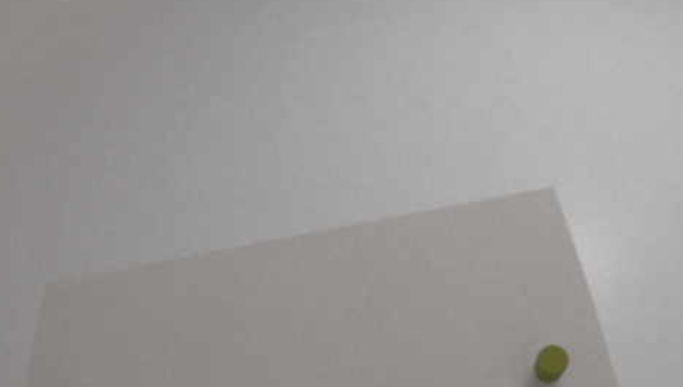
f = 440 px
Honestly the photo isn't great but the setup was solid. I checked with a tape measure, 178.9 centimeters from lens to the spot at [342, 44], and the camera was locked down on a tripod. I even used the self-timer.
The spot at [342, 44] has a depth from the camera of 178.9 centimeters.
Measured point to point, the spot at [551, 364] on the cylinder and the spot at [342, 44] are 168.1 centimeters apart.
